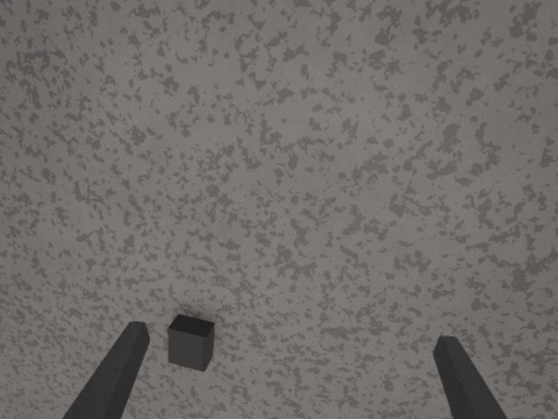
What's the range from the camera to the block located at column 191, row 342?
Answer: approx. 24 cm
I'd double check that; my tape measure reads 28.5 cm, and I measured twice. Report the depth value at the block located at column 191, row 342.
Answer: 28.5 cm
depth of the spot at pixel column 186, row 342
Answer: approx. 28.6 cm
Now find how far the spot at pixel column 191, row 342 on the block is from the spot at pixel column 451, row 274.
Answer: approx. 19.5 cm
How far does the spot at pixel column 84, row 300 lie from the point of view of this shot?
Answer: approx. 32.3 cm
